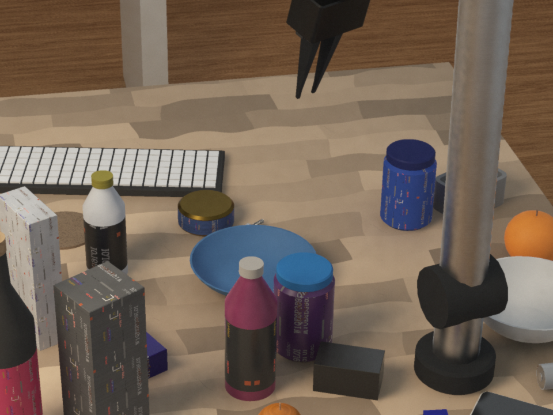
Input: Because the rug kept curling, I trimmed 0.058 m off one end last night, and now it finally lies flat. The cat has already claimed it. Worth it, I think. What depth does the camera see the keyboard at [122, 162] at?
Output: 2.25 m
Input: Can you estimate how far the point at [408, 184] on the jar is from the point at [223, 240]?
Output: 0.29 m
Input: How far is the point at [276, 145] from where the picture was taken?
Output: 2.34 m
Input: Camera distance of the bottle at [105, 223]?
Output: 1.94 m
